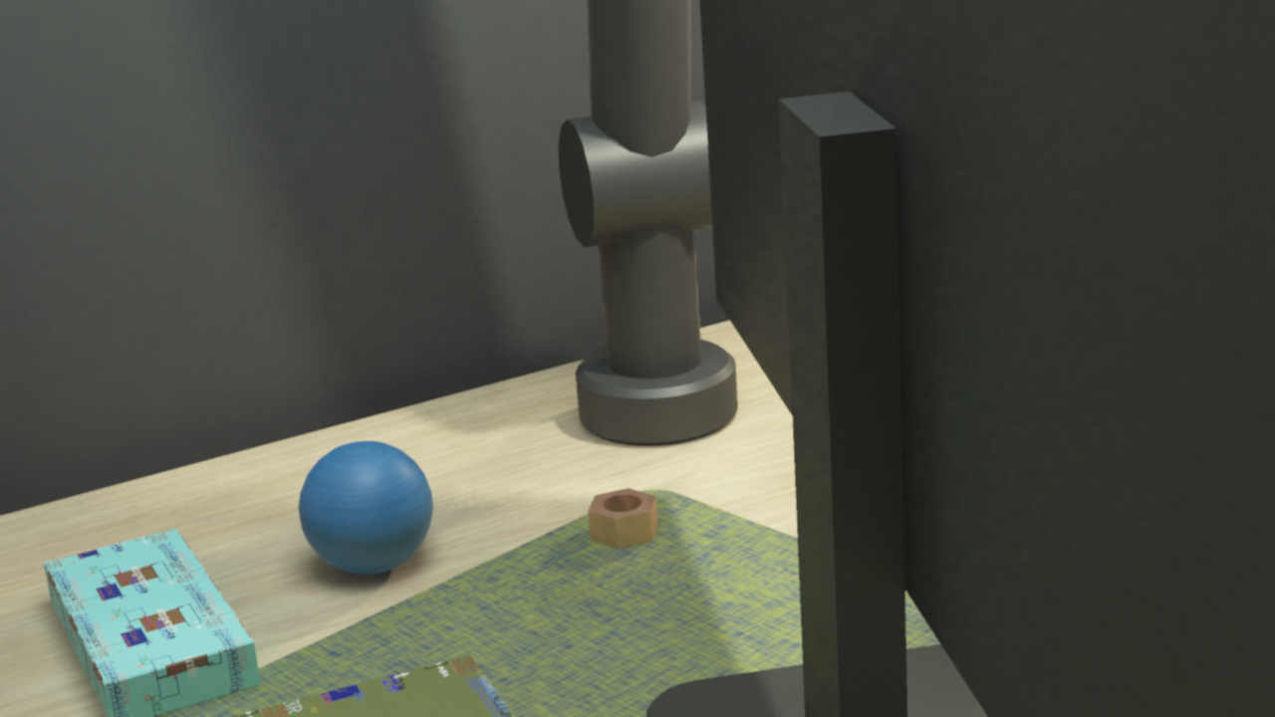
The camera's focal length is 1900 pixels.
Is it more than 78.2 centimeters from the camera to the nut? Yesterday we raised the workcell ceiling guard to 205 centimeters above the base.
Yes
